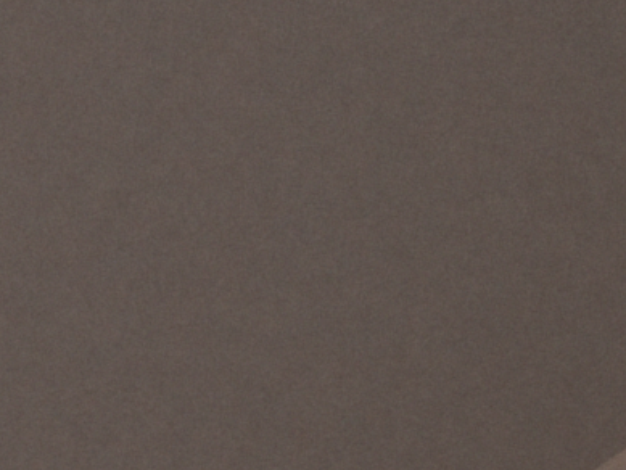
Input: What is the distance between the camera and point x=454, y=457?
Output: About 43.6 centimeters.
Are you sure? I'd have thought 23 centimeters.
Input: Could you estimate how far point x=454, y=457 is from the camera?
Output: About 43.6 centimeters from the camera.
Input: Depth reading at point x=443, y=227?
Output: I'd say 39.9 centimeters.
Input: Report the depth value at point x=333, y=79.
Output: It's roughly 35.2 centimeters from the lens.
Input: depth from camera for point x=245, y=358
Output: About 36 centimeters.
